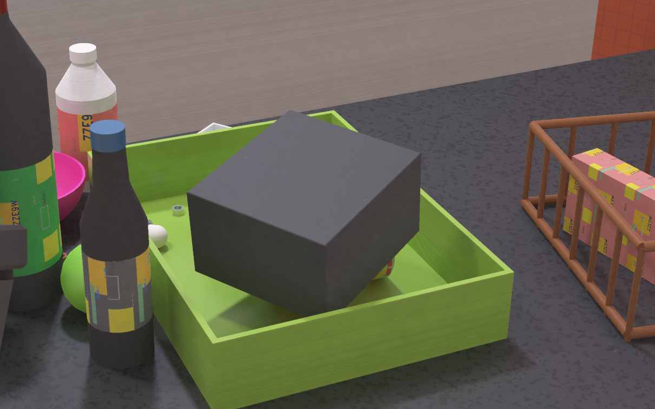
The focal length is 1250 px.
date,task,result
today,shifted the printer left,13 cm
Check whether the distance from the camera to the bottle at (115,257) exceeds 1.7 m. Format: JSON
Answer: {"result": false}
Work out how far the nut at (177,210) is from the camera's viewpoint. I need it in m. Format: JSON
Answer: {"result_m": 1.396}
